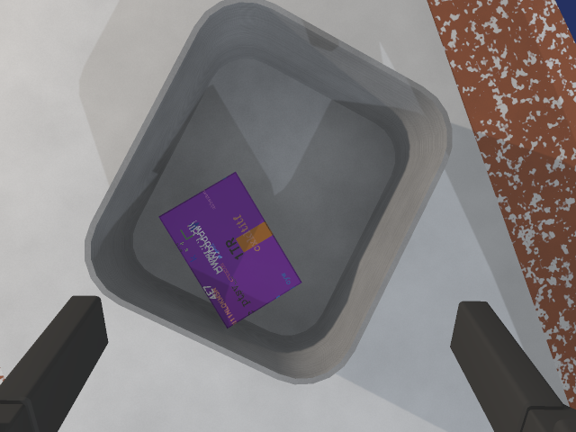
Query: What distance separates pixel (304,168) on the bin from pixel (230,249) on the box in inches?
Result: 3.3
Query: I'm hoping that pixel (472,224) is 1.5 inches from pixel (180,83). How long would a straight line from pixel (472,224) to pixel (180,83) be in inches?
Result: 8.4
